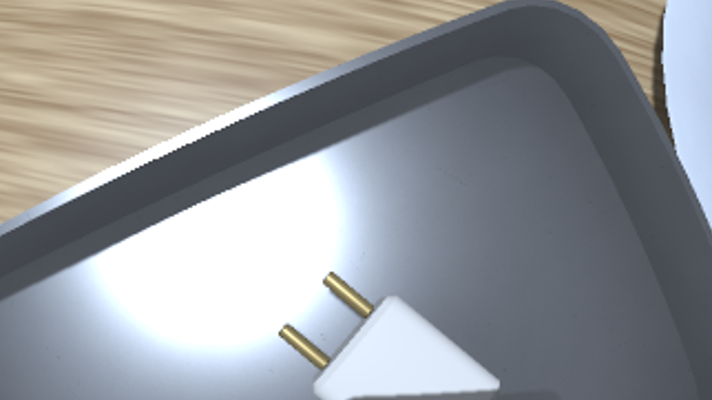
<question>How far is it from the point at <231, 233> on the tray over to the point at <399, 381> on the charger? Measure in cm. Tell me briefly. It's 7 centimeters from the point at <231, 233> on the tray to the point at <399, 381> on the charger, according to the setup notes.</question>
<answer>Straight line: 7cm.</answer>
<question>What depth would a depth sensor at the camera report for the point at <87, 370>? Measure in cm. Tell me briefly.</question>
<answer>Depth: 16.2cm.</answer>
